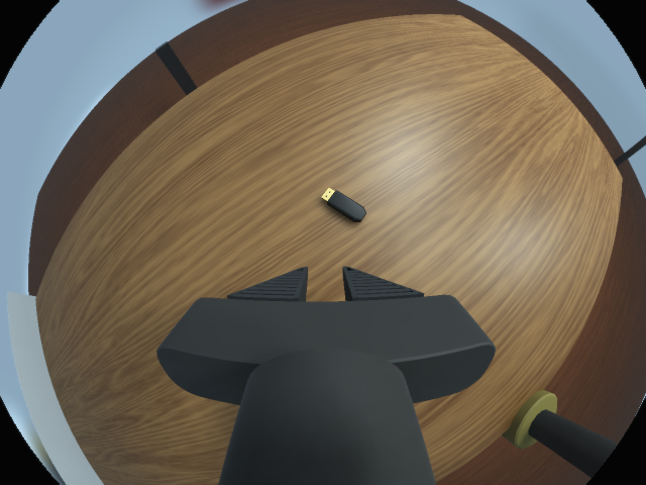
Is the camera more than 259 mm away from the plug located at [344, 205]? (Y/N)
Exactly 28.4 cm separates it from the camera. Y.
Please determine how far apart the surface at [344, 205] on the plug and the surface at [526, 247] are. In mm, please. 307 mm.
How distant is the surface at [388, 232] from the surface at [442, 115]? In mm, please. 263 mm.
